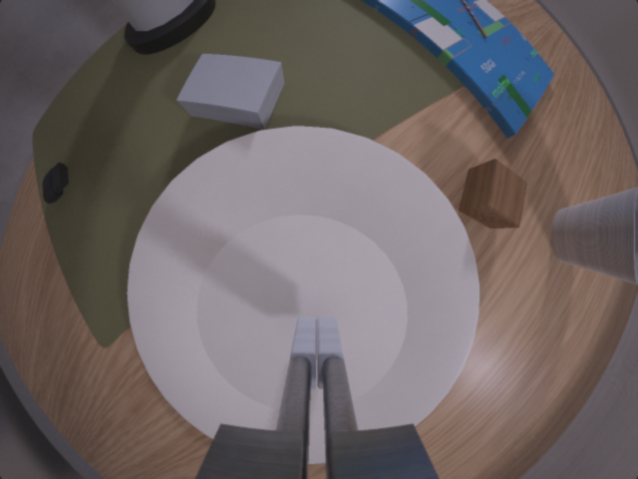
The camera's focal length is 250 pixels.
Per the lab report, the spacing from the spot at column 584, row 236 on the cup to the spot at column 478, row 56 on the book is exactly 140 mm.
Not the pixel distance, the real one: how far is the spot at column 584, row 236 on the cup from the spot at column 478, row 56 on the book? 140 mm.
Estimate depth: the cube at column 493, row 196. ~96 mm.
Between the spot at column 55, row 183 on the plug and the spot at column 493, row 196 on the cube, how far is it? ~268 mm.
